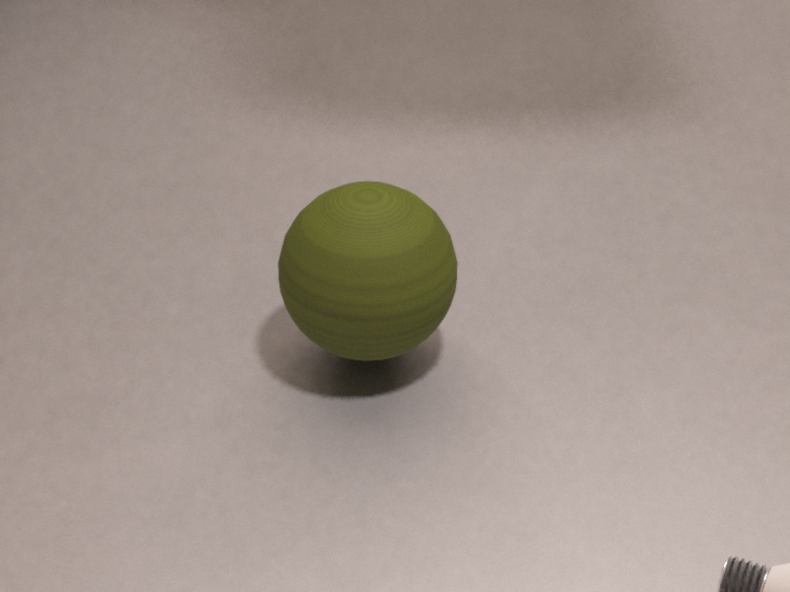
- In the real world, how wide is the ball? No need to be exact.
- 6 centimetres
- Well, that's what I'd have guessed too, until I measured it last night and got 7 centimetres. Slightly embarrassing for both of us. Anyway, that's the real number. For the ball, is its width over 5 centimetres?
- Yes
